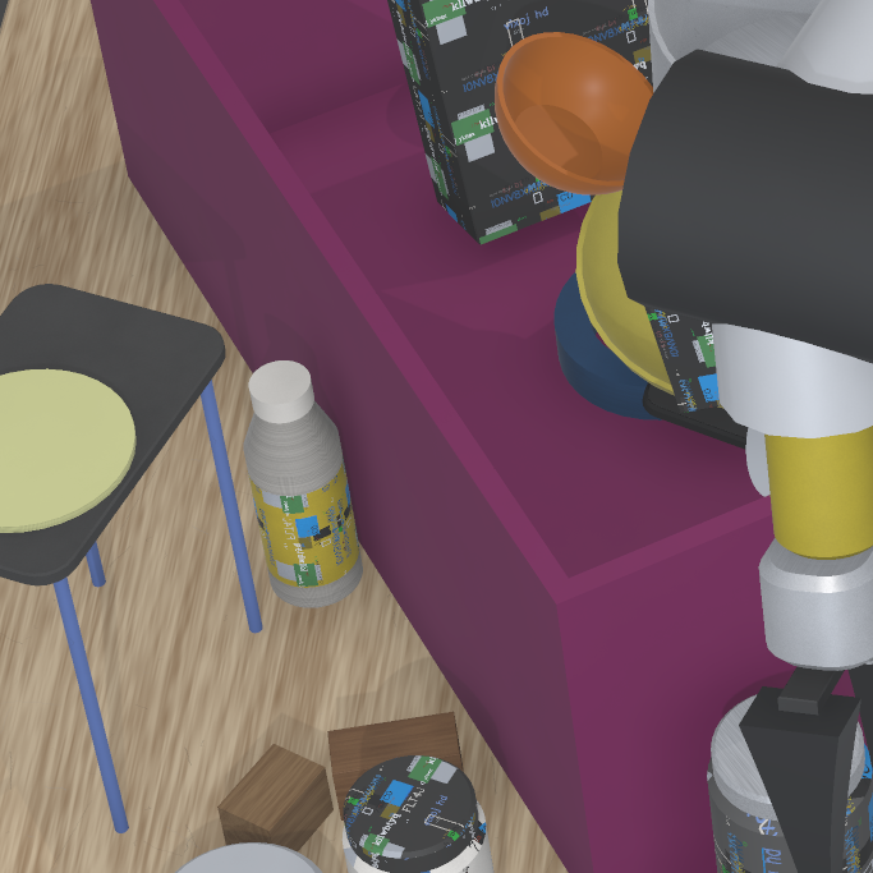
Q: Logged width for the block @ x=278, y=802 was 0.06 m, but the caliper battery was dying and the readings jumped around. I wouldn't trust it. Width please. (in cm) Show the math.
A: Depth ~ 215.9 cm
Edge pixels: (246, 841), (315, 763)
Size in the image = sqrt((315 - 246)**2 + (841 - 763)**2) = 104 px
Focal length ~ 4590 px
Actual size = depth * size in the image / focal length = 215.9 * 104 / 4590 = 4.9 cm
